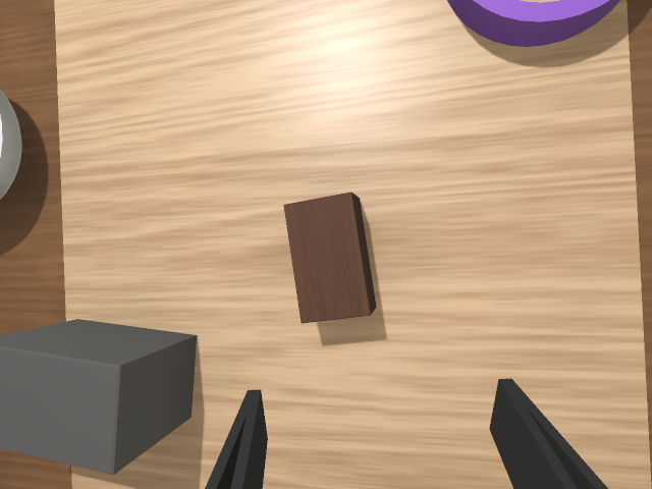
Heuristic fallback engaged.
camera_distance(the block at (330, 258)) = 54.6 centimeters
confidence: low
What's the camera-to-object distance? Maybe 20.4 centimeters.
